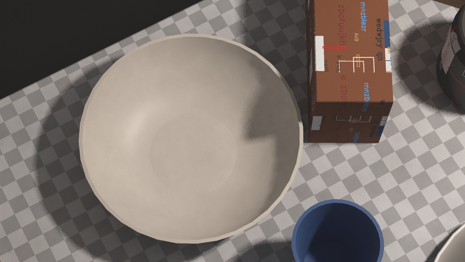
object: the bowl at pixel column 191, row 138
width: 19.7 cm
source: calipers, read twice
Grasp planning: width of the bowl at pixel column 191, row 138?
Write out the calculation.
True size = 19.7 cm (given)
So the width is 19.7 cm.
